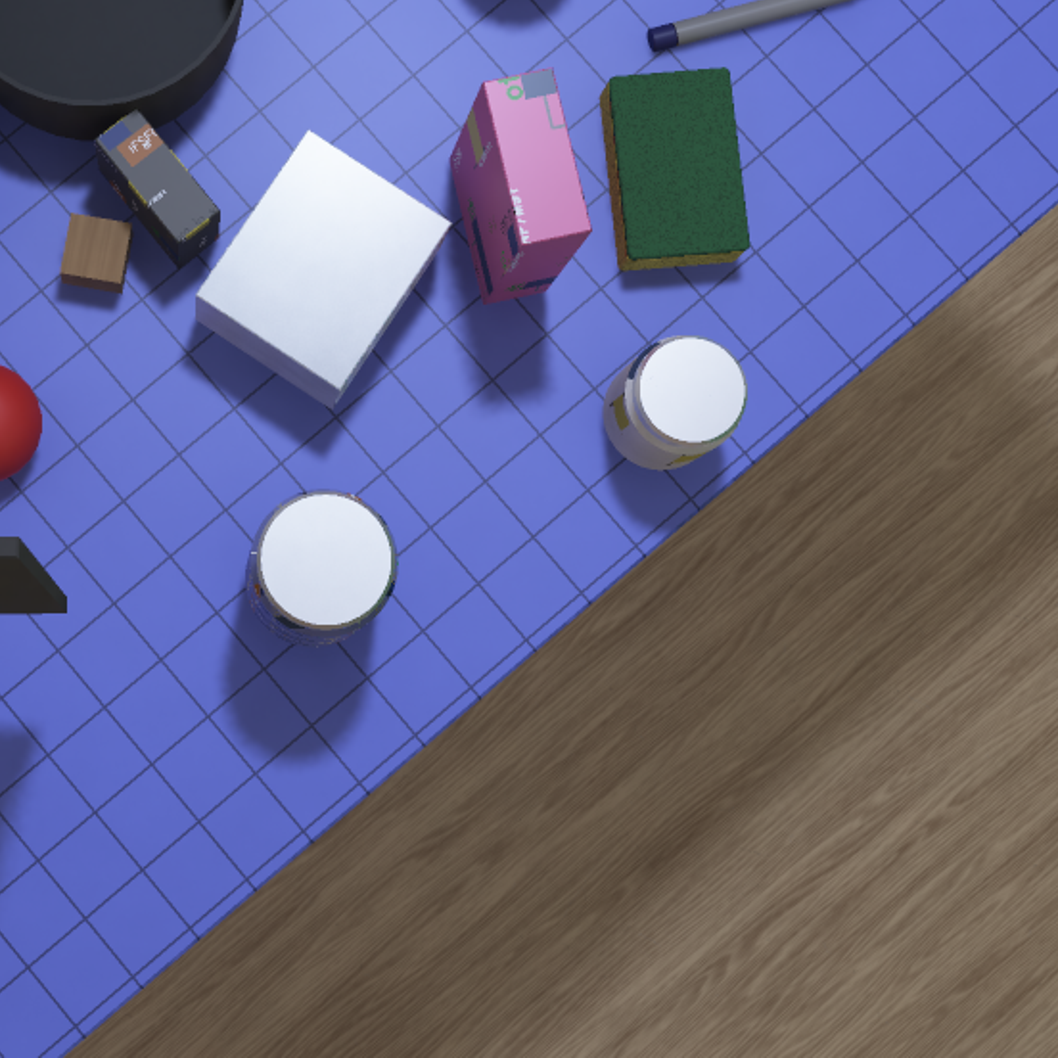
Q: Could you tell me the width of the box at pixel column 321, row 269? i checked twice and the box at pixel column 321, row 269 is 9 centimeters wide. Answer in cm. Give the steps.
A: Physical size = 9.0 cm (as stated)
No estimate is needed, so the answer is 9.0 cm.
